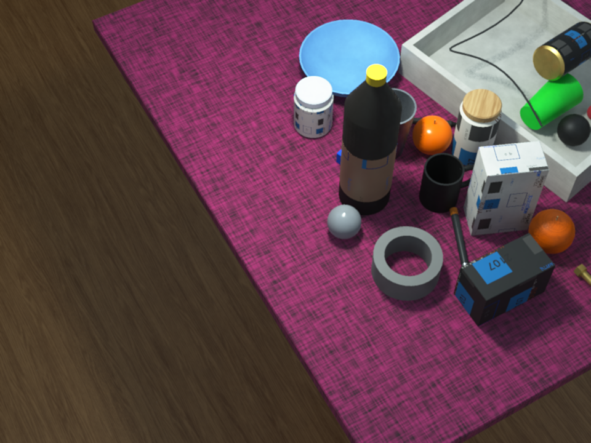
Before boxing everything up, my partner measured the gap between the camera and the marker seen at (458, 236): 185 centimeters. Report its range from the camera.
185 centimeters
